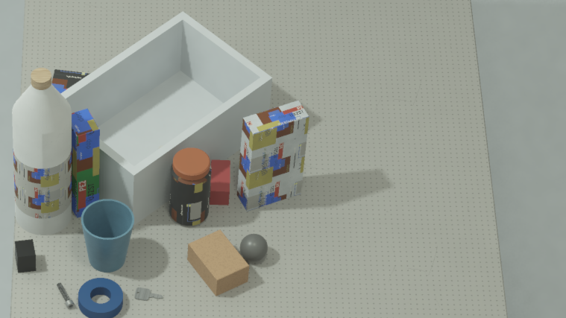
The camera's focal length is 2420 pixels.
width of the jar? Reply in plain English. Around 0.06 metres, I'd say.
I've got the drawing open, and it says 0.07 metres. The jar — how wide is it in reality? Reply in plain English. 0.07 metres
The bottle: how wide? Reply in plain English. 0.1 metres
